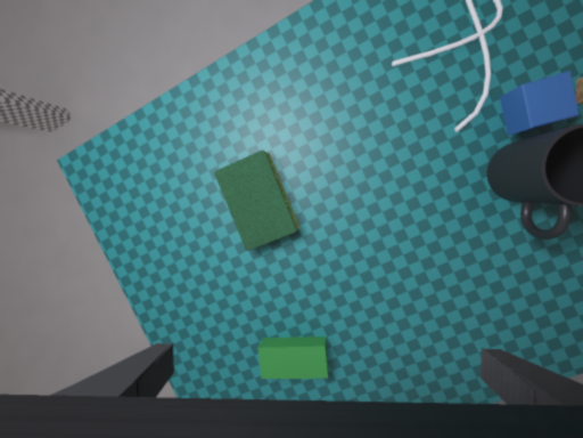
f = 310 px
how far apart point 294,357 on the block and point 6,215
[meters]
Around 1.546 m.
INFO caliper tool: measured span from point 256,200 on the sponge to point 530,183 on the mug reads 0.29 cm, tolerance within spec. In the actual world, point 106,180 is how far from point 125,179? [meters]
Around 0.031 m.
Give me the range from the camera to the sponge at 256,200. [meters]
Around 0.384 m.
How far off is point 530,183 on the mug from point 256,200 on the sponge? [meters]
That 0.29 cm doesn't fit this picture. I'd estimate 0.287 m.
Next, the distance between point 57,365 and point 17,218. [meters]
Around 0.662 m.
